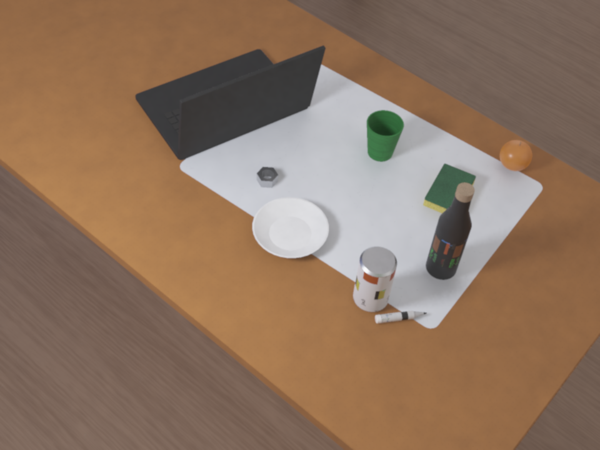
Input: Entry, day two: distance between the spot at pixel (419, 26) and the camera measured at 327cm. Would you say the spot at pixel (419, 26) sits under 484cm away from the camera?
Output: Yes.
